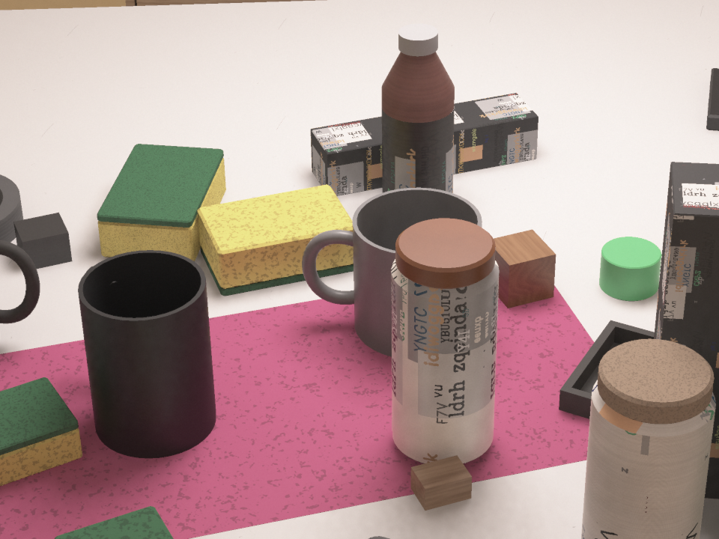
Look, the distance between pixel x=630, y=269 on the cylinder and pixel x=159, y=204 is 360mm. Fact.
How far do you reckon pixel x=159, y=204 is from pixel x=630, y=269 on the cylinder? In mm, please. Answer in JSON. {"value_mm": 360}
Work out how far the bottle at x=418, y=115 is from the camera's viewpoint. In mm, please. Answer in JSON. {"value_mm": 1302}
